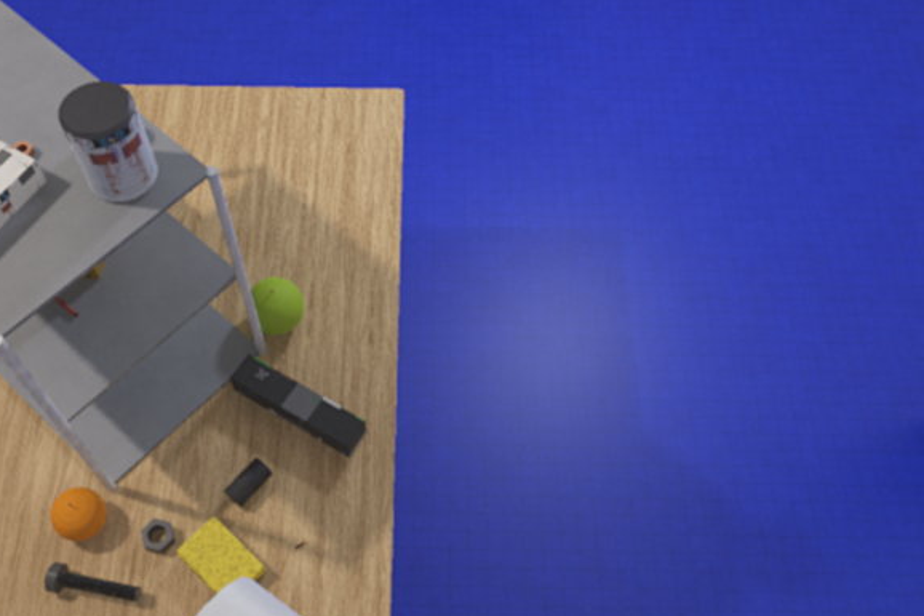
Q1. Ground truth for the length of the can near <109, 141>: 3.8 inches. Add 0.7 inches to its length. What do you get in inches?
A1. 4.5 inches.

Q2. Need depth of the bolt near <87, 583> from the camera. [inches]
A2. Roughly 38.1 inches.

